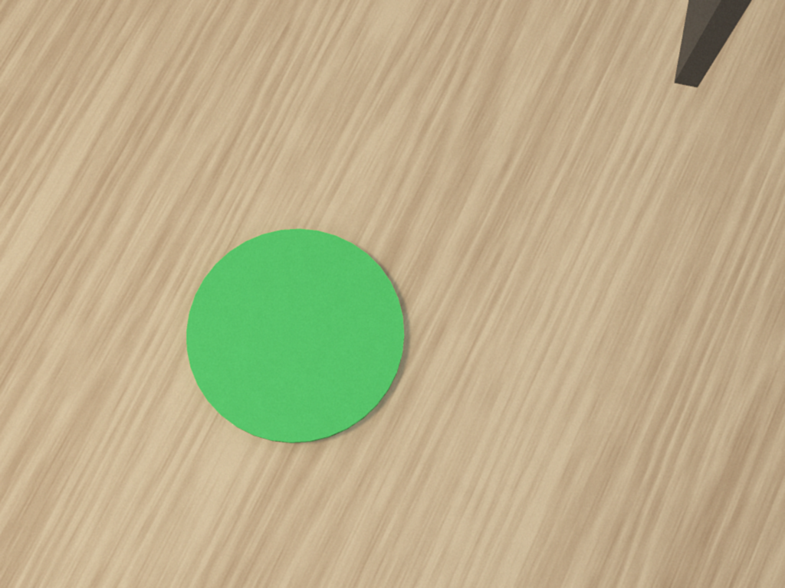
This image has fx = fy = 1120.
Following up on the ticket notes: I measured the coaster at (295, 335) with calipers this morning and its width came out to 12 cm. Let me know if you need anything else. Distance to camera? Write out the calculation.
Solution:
True span ≈ 12.0 cm (your figure)
Edge pixels: (199, 287), (391, 383)
Apparent span = √((391 − 199)² + (383 − 287)²) = 215 px
Distance from the camera = focal length × true span ÷ apparent span = 1120 × 12.0 ÷ 215 = 62.5 cm
